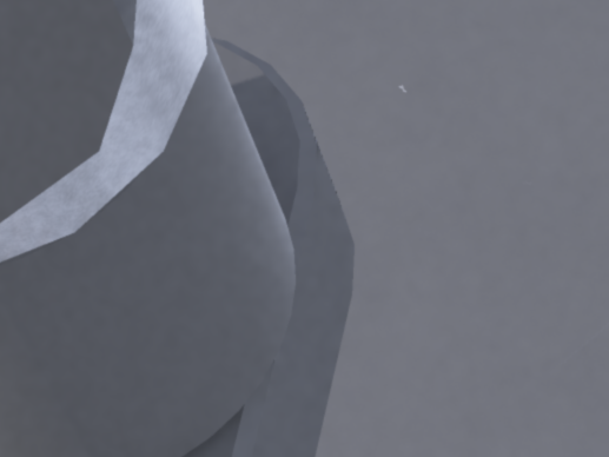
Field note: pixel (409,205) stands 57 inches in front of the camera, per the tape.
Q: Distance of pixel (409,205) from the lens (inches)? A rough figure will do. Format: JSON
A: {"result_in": 57}
